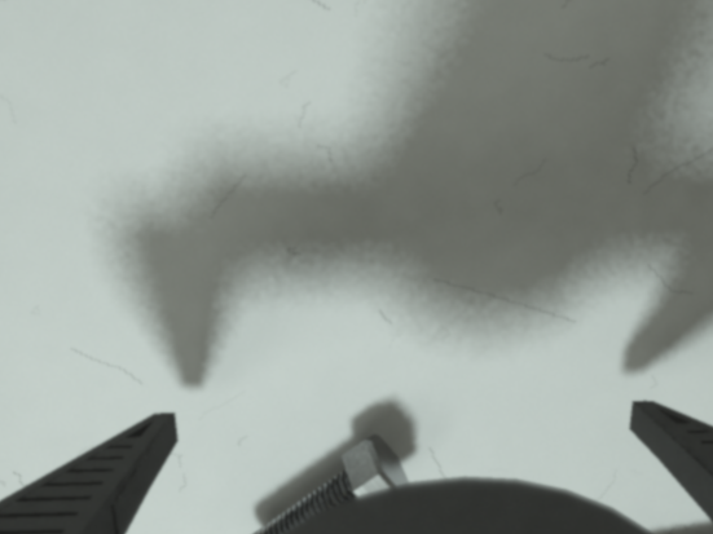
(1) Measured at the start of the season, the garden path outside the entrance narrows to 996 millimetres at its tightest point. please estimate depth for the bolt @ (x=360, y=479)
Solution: 113 millimetres
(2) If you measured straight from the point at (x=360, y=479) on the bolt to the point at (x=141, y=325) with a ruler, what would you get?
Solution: 62 millimetres
